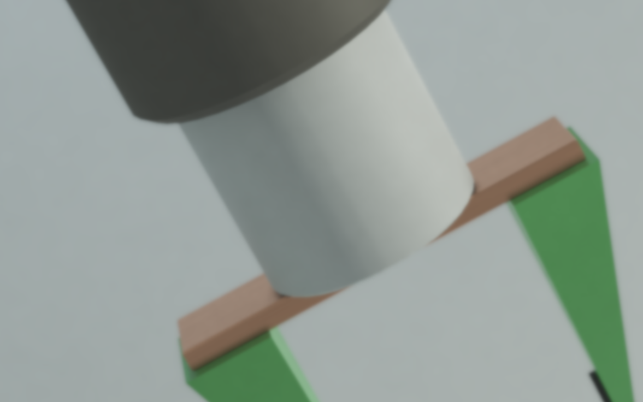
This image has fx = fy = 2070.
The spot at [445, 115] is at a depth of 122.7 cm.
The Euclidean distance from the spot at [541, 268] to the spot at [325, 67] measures 10.3 cm.
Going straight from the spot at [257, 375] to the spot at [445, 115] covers 66.6 cm.
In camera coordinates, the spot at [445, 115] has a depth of 122.7 cm.
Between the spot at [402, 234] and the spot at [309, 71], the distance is 5.2 cm.
